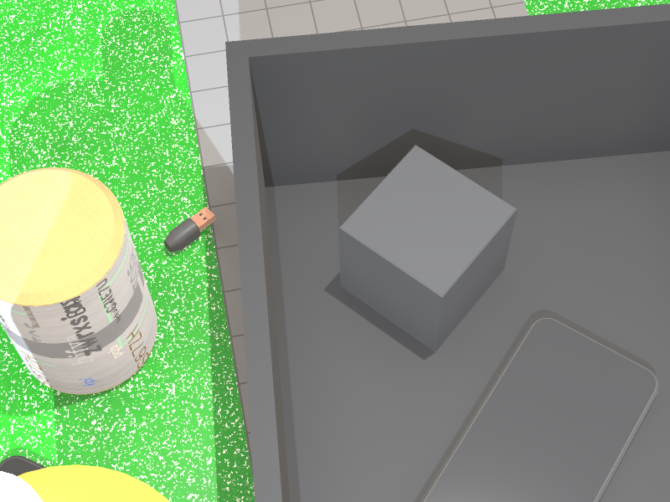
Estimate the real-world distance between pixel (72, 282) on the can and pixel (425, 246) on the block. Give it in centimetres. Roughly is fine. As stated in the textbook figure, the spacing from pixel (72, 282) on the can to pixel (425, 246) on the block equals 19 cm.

19 cm

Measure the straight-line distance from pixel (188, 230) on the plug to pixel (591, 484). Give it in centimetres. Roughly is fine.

I get 28 cm.

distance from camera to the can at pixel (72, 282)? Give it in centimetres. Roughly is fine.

59 cm.

